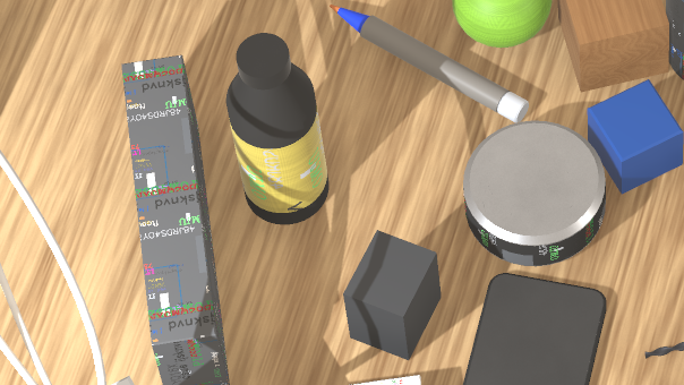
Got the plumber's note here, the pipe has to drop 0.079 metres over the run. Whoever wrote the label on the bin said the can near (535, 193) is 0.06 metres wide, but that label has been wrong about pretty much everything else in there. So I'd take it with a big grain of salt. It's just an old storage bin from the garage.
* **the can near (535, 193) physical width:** 0.08 metres.
